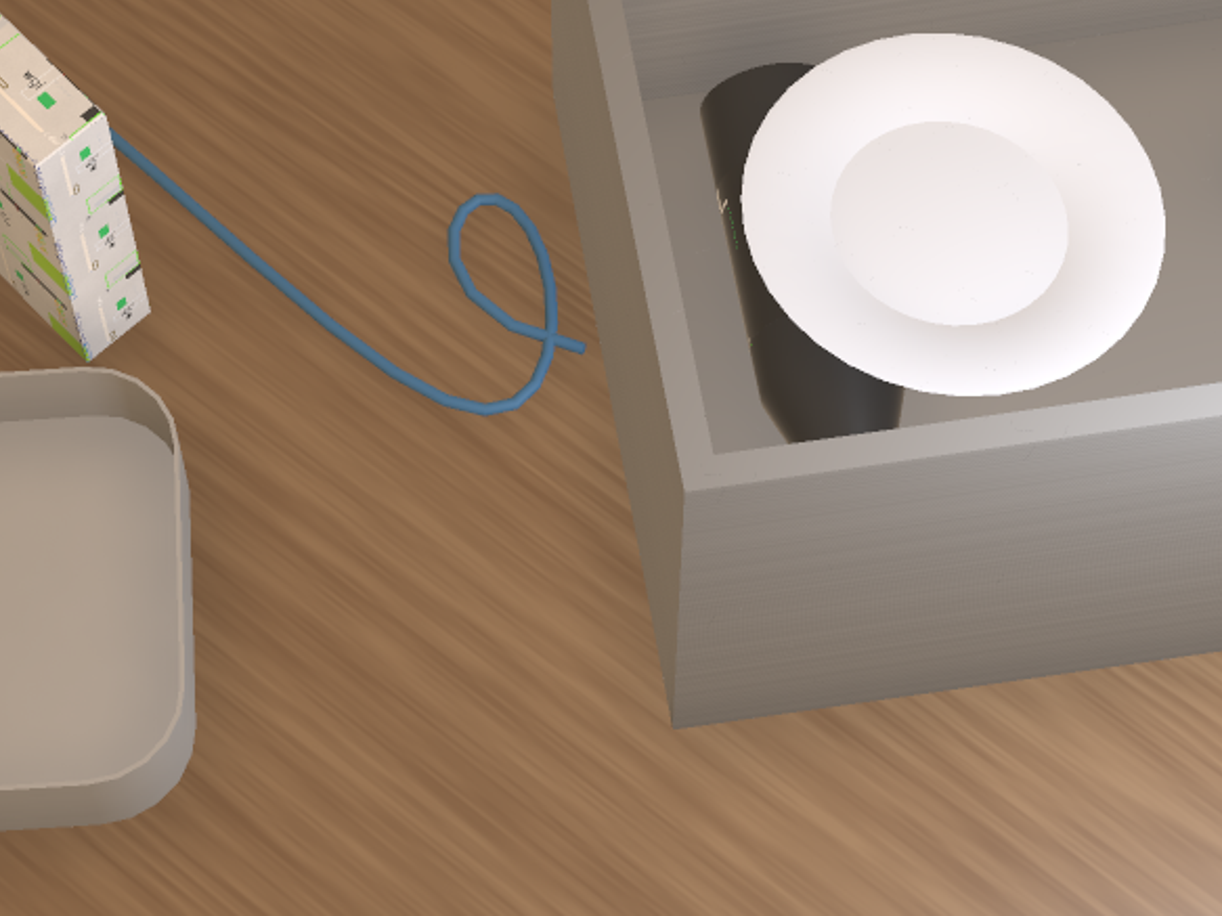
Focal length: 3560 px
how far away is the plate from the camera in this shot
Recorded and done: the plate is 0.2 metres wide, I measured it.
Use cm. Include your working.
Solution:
Physical size = 20.0 cm (your figure)
Opposite edges: (743, 214), (1164, 214)
Apparent size = 1164 - 743 = 421 px
Depth = focal length * physical size / apparent size = 3560 * 20.0 / 421 = 169.1 cm
